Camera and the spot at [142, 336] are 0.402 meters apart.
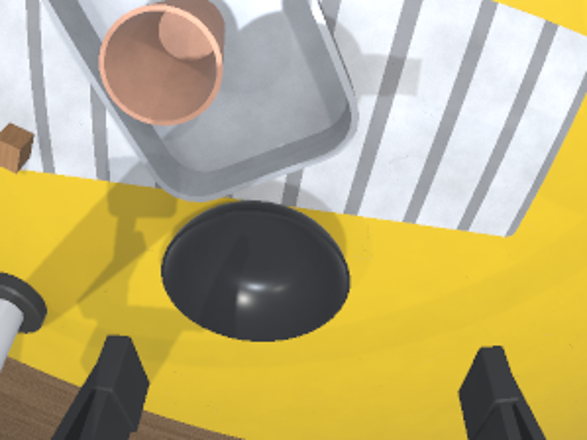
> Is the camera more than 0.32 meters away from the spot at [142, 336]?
yes
